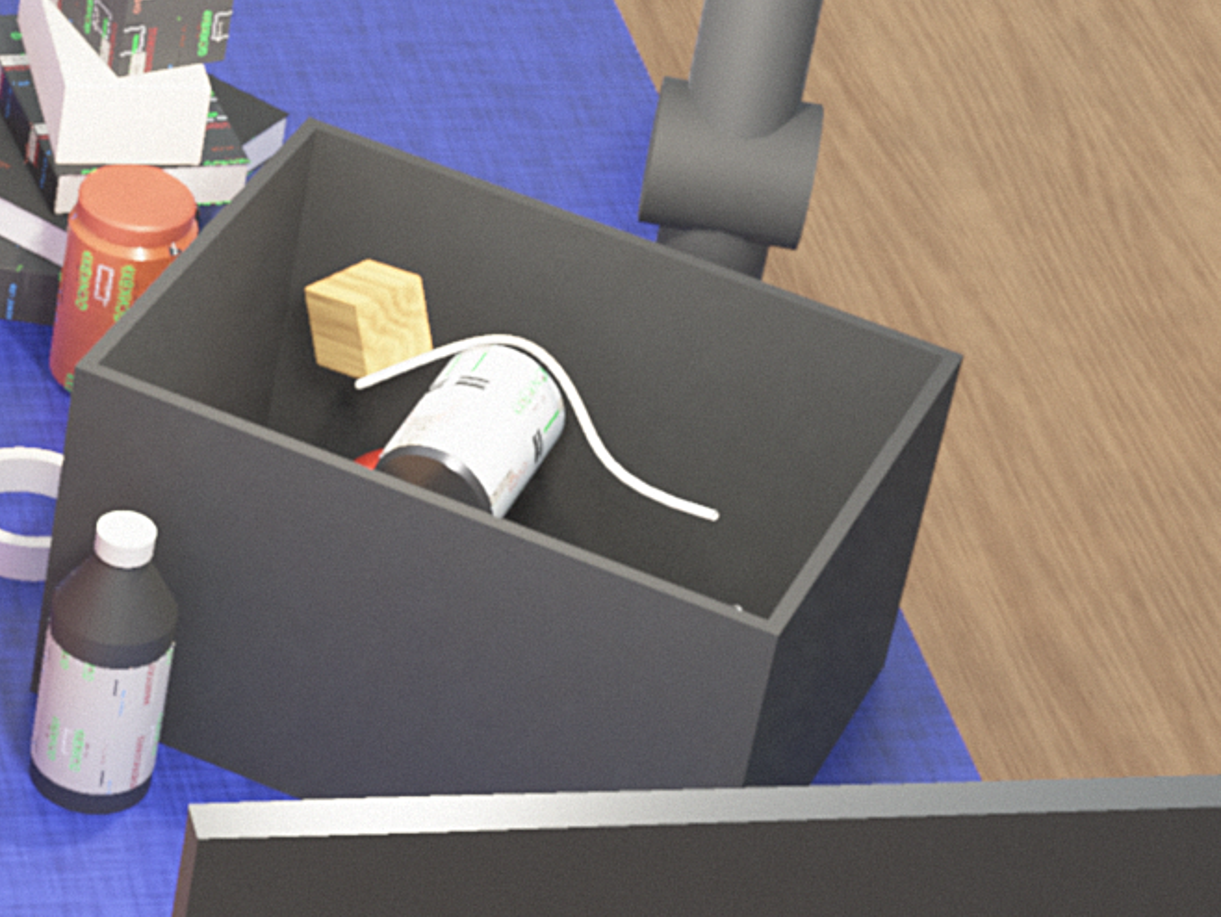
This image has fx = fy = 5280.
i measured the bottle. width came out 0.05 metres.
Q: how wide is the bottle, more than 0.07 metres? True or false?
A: false
